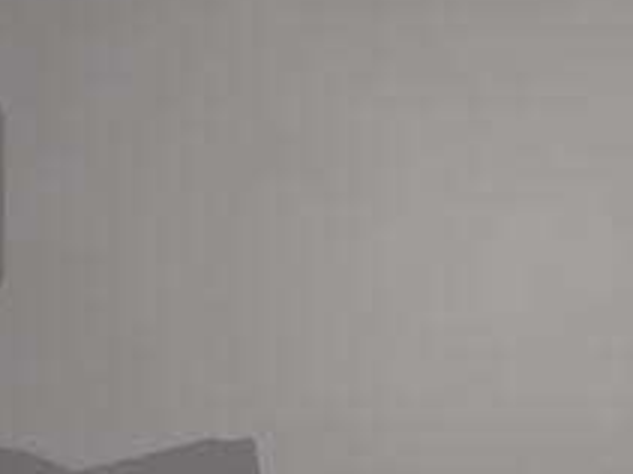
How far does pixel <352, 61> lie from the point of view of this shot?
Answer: I'd say 17 cm.
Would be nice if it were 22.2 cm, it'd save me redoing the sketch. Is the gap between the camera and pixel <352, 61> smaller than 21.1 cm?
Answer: yes
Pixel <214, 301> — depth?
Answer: Roughly 16.8 cm from the viewpoint.
